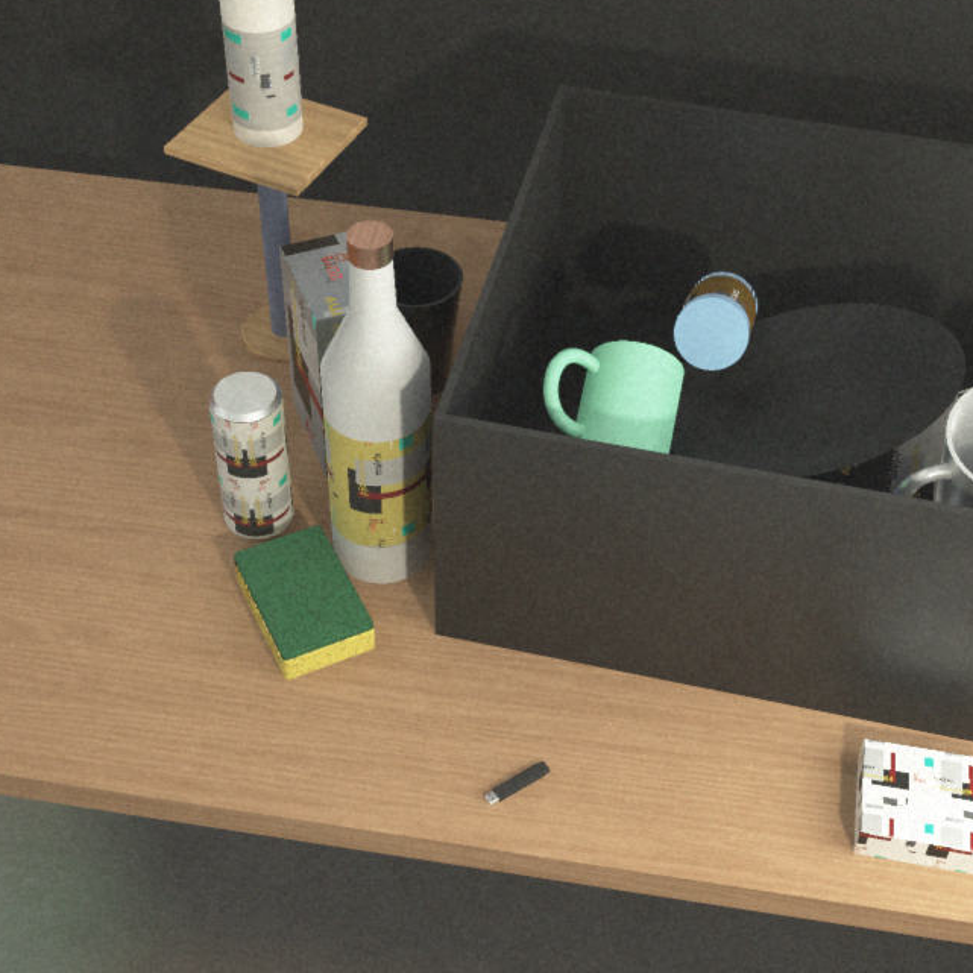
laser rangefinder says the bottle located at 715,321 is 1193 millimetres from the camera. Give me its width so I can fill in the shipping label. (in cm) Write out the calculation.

Depth ≈ 119.3 cm (your figure)
Edges: (682, 309), (751, 332)
Apparent size = √((751 - 682)² + (332 - 309)²) = 73 px
Focal length ≈ 1660 px
Actual size = depth × apparent size / focal length = 119.3 × 73 / 1660 = 5.2 cm
